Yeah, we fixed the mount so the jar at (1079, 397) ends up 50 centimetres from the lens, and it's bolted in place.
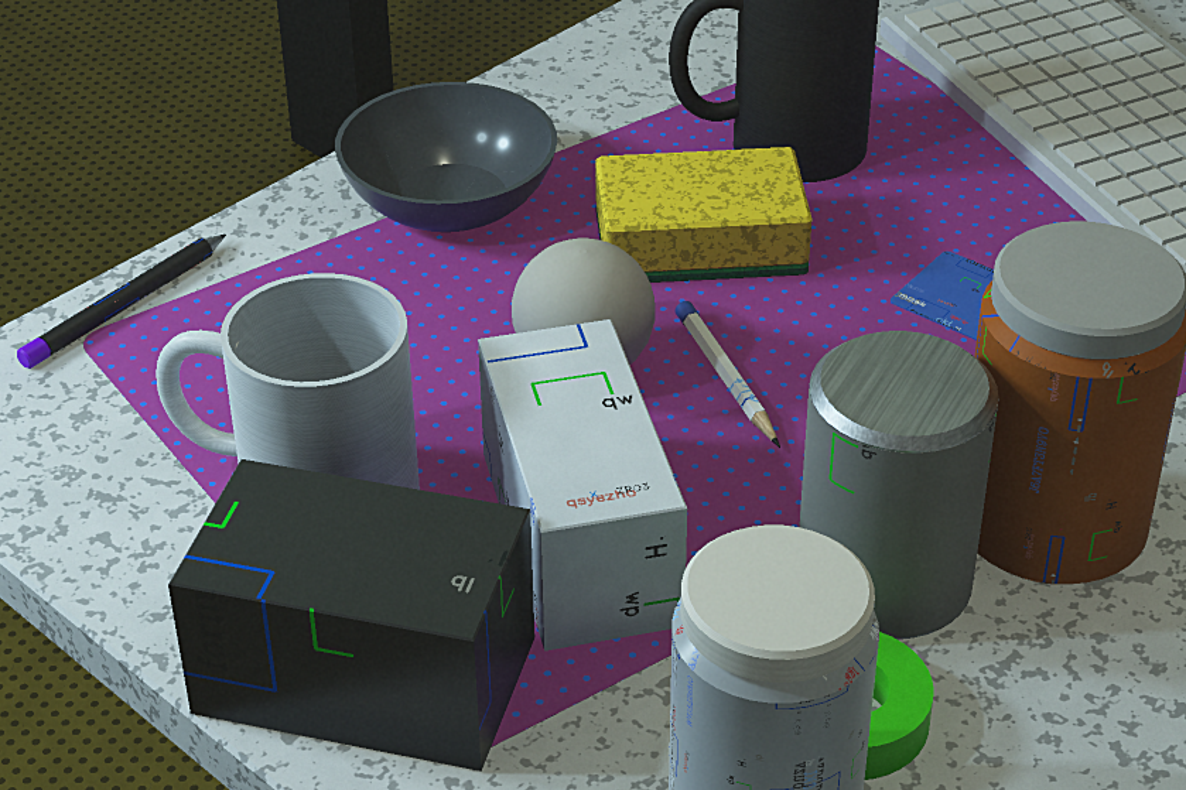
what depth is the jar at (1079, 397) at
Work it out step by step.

Depth = 50.0 cm (your figure)
No estimate is needed, so the answer is 50.0 cm.
